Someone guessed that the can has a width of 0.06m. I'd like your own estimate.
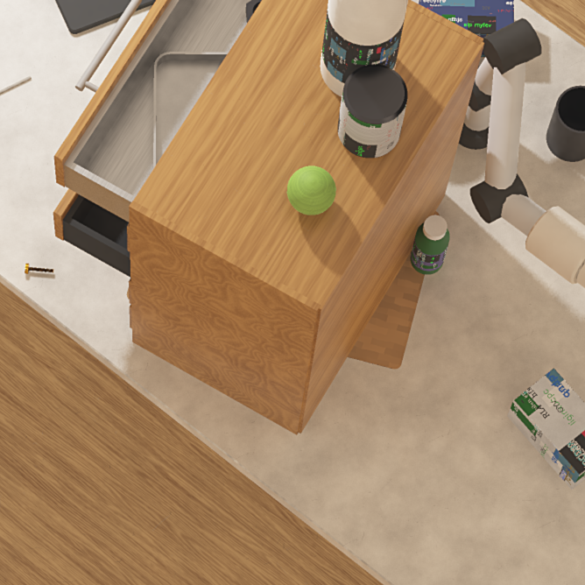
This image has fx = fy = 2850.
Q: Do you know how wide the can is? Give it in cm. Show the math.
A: Distance ≈ 323.8 cm
Opposite edges: (341, 104), (402, 117)
Size in the image = √((402 − 341)² + (117 − 104)²) = 62 px
Real size = distance × size in the image ÷ focal length = 323.8 × 62 ÷ 2850 = 7.0 cm
